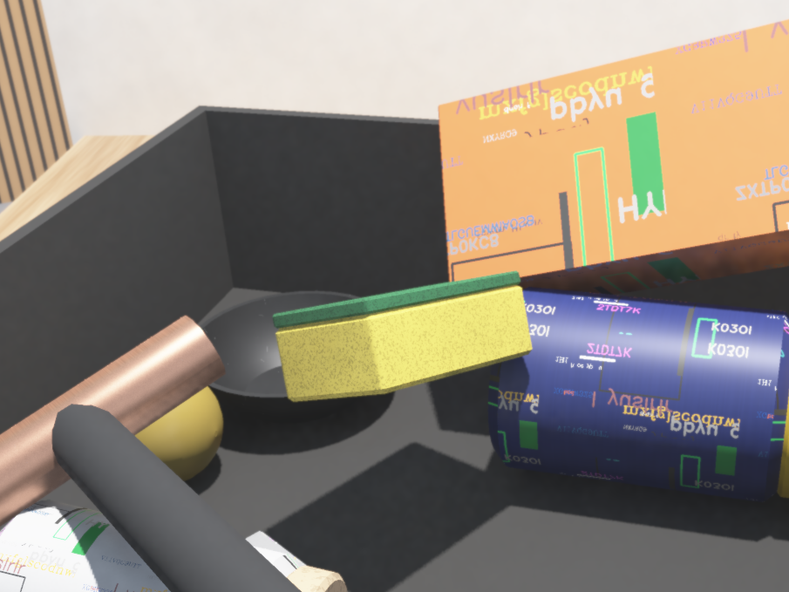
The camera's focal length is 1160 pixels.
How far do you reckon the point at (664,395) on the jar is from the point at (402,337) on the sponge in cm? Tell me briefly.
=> 12.2 centimeters or so.
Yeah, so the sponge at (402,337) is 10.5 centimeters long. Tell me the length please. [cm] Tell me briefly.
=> 10.5 centimeters.
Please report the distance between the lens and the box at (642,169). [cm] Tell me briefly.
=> 51.8 centimeters.
